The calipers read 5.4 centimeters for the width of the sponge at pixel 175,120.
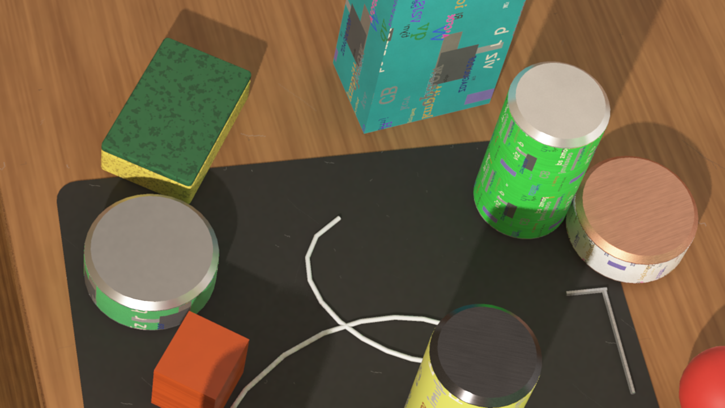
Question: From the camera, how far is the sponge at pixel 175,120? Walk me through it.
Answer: Actual size ≈ 5.4 cm (as stated)
Edges: (130, 95), (221, 145)
Apparent size = √((221 - 130)² + (145 - 95)²) = 104 px
Focal length ≈ 1750 px
Distance from the camera = focal length × actual size / apparent size = 1750 × 5.4 / 104 = 90.9 cm
